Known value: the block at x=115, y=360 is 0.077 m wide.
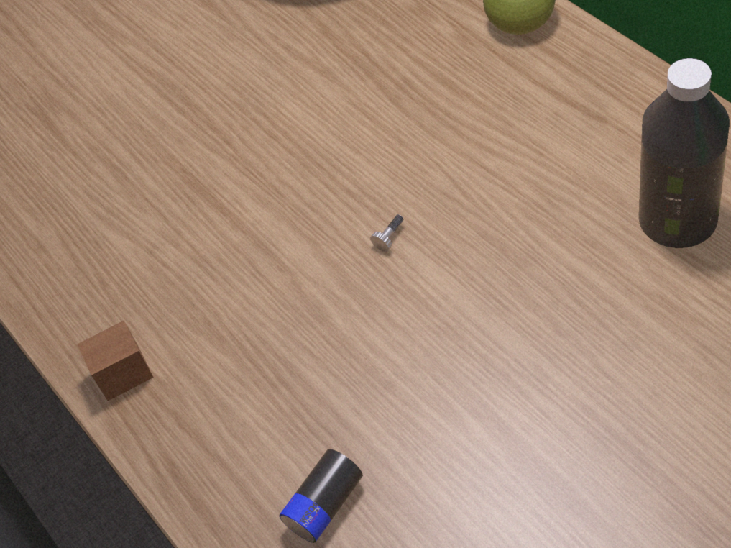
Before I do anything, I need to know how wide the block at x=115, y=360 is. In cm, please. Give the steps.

True size = 7.7 cm (from the question)
No estimate is needed, so the answer is 7.7 cm.
